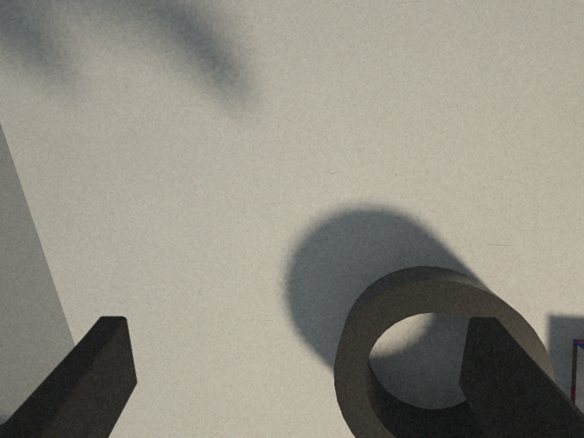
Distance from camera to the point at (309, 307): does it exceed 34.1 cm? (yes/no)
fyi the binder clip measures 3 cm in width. No
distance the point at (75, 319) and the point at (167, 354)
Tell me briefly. approx 8.3 cm
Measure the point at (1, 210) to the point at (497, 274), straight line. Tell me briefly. They're about 146.3 cm apart.
